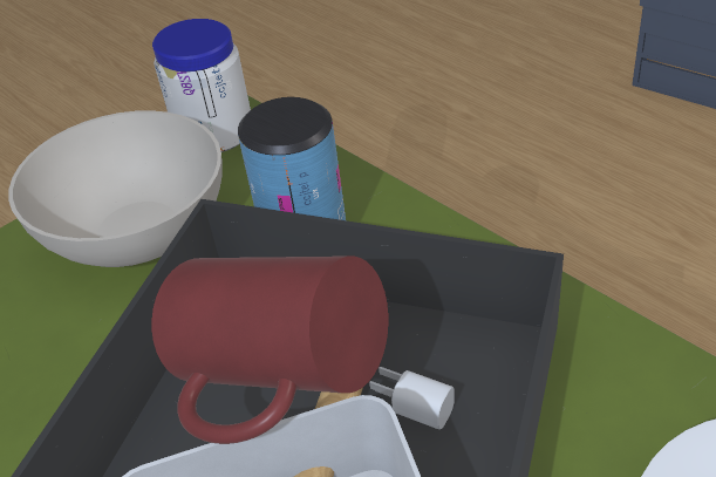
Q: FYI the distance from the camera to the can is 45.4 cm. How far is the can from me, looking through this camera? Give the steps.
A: Distance ≈ 45.4 cm, as given
Answer: 45.4 cm
